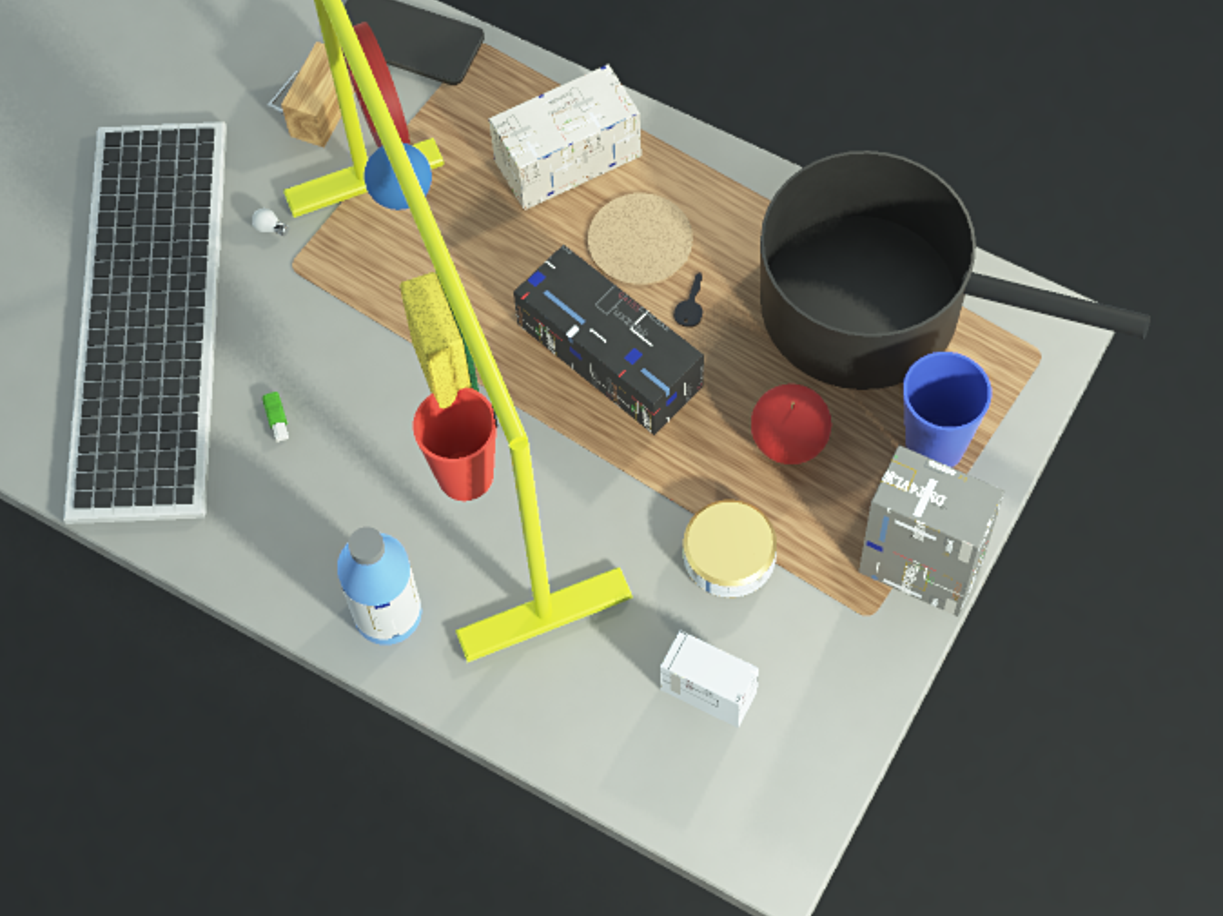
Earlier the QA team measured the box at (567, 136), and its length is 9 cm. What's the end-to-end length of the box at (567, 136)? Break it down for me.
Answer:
Actual size = 9.0 cm, as given
Answer: 9.0 cm
